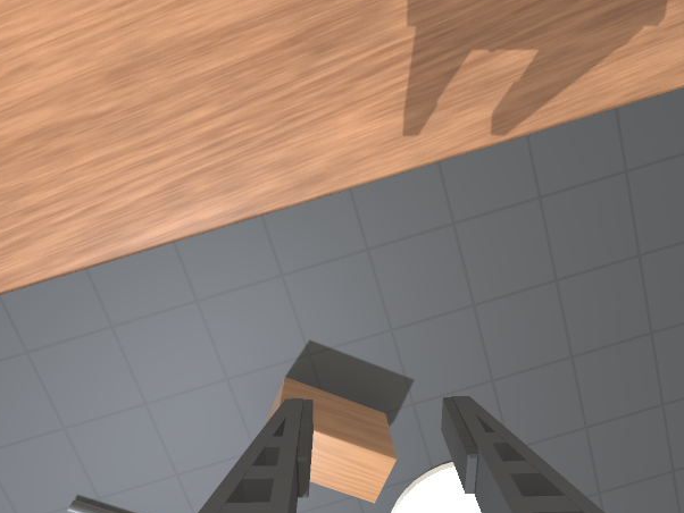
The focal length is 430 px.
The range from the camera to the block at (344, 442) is 0.2 m.
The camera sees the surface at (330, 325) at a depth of 0.22 m.
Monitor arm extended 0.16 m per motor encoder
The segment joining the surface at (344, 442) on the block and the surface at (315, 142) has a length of 0.14 m.
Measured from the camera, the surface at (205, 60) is 0.2 m away.
